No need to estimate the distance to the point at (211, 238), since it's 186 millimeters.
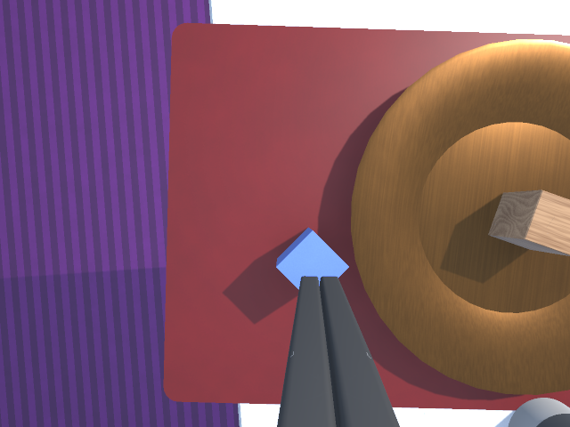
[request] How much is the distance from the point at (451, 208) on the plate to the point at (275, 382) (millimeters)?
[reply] It comes to 157 millimeters.
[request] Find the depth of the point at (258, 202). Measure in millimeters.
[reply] The depth is 186 millimeters.
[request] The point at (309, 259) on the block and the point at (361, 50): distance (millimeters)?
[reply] Straight line: 136 millimeters.
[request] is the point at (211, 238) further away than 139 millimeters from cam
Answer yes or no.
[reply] yes
